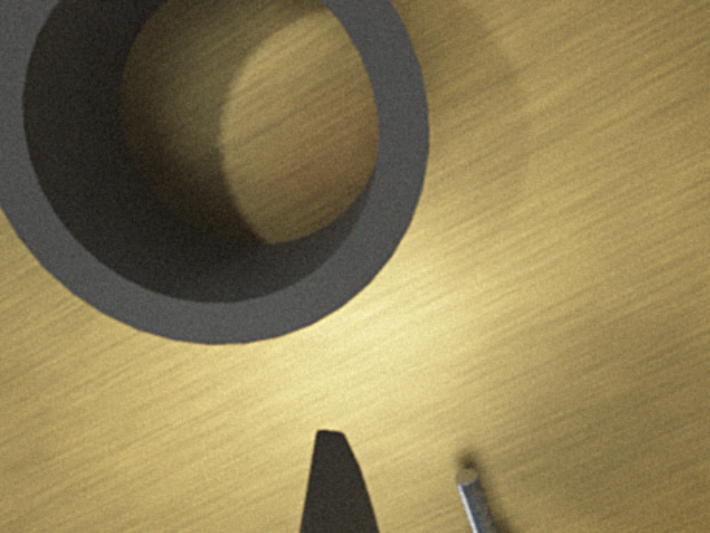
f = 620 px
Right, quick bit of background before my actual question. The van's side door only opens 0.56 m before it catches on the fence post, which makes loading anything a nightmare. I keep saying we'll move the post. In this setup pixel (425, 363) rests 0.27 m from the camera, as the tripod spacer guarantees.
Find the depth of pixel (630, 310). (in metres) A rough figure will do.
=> 0.26
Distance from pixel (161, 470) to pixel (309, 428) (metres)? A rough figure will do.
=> 0.07
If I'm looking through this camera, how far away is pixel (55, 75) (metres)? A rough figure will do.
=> 0.19
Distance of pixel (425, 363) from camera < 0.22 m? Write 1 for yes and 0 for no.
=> 0
